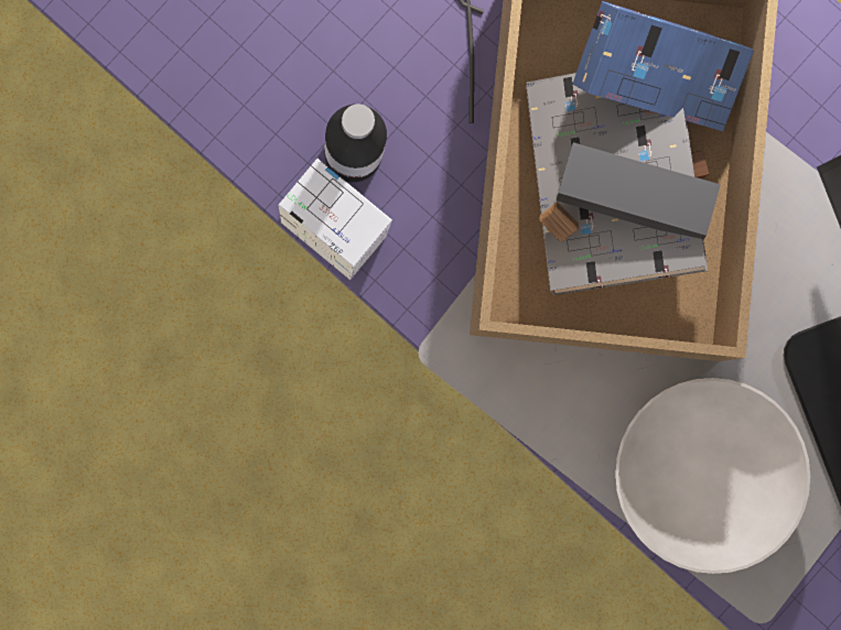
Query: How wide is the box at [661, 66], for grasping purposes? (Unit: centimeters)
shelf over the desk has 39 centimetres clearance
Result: 9
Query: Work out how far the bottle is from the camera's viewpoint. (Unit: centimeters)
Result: 184
